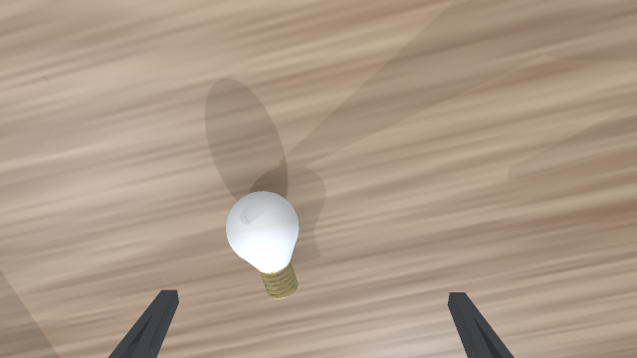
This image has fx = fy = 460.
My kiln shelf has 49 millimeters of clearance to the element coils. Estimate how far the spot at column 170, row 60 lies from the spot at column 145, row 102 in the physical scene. ~17 millimeters
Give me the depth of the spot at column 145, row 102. ~154 millimeters
